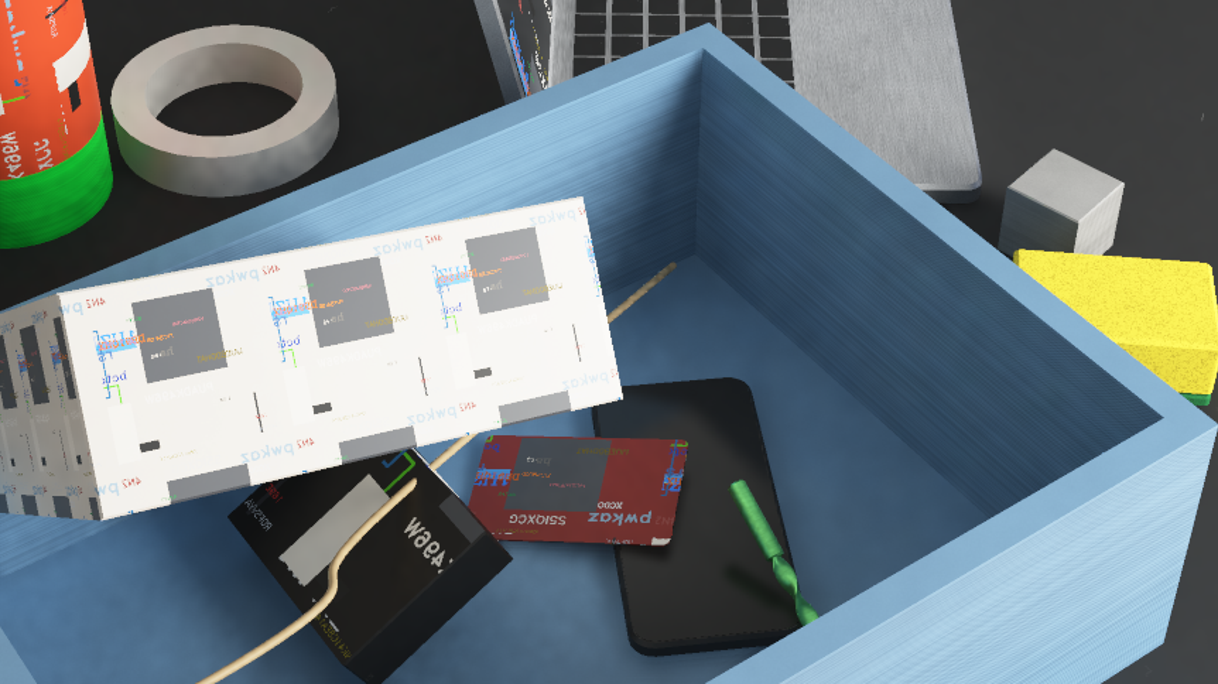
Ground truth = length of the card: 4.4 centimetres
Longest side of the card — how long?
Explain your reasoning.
True size ≈ 4.4 cm (from the question)
So the length is 4.4 cm.
